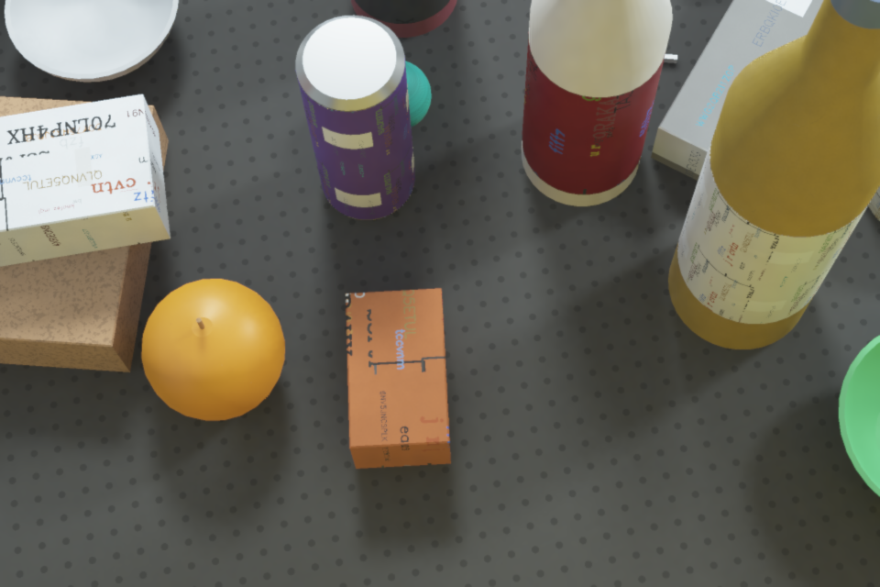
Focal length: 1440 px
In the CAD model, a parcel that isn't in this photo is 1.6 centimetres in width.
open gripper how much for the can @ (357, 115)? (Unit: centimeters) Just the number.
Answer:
5.1
